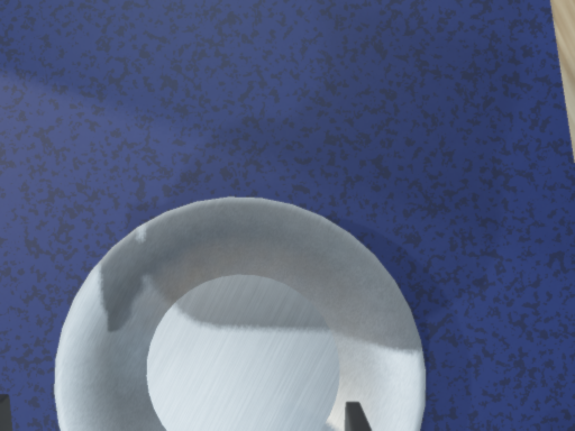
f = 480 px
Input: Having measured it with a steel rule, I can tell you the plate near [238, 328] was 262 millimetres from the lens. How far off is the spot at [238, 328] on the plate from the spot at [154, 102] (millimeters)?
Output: It comes to 134 millimetres.
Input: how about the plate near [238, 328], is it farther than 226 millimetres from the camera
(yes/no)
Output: yes
